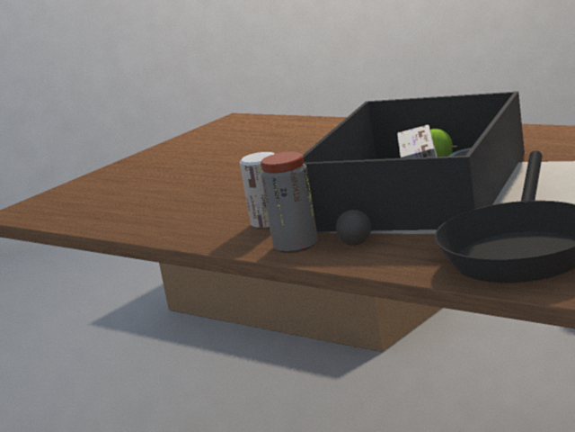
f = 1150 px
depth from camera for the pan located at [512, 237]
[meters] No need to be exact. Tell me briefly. Roughly 1.8 m from the viewpoint.
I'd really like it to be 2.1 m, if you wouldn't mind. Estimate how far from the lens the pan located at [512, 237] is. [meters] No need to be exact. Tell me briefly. Around 1.8 m.
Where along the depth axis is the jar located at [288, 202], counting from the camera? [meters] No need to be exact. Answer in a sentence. The camera is 1.8 m from the jar located at [288, 202].
